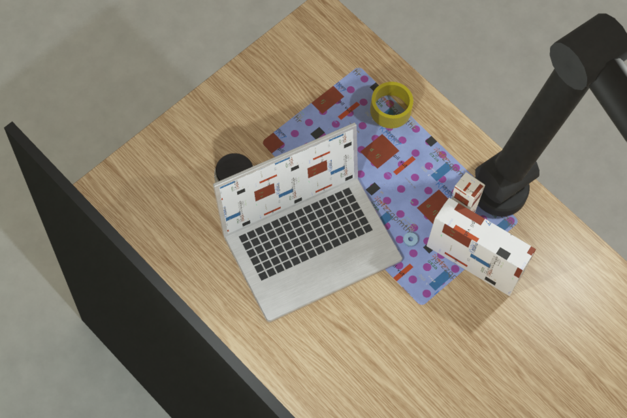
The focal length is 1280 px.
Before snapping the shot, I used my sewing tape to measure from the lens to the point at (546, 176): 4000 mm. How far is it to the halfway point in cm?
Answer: It works out to 200 cm.
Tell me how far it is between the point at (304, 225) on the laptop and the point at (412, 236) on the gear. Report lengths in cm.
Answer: Straight line: 26 cm.
